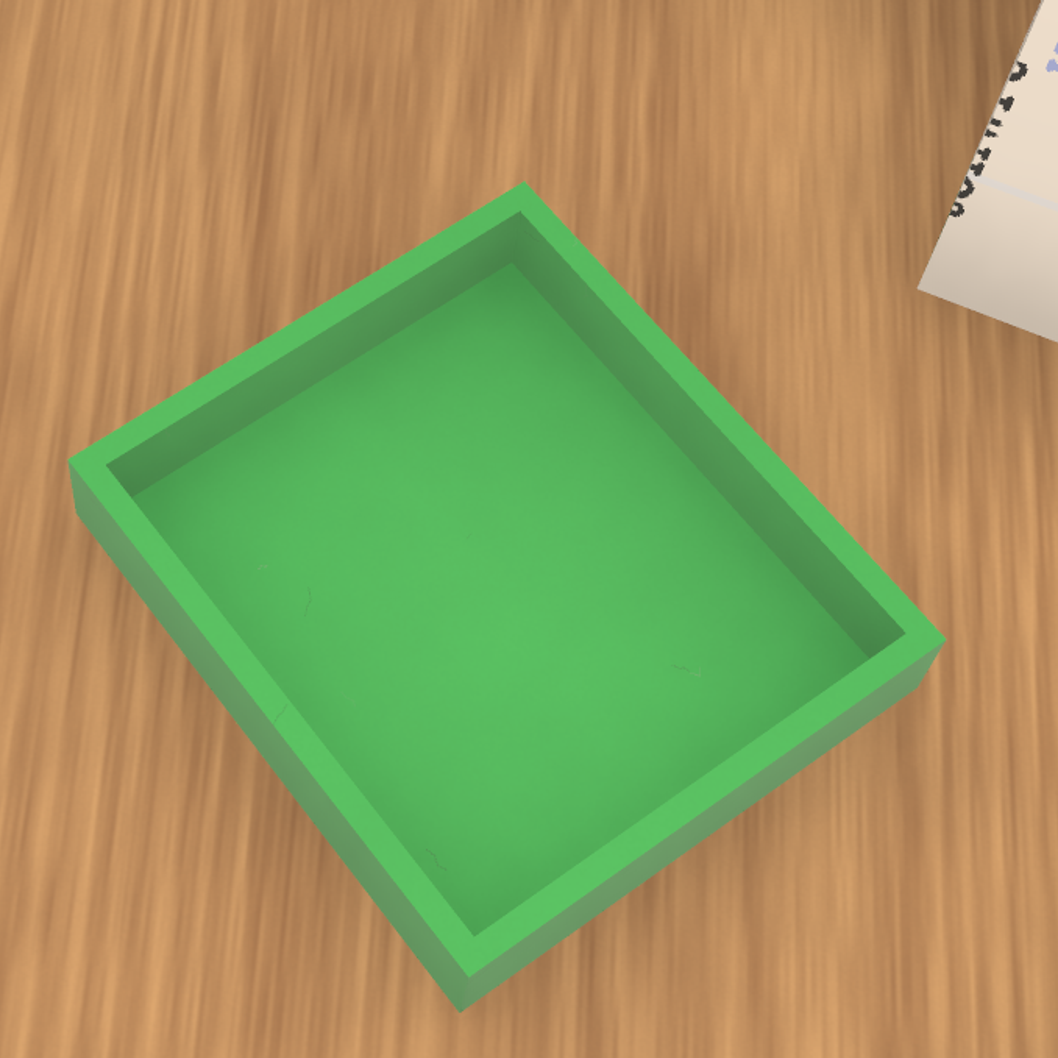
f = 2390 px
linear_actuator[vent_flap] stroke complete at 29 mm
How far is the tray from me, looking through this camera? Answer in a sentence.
In camera coordinates, the tray has a depth of 379 mm.

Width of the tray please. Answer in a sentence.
The tray measures 92 mm across.

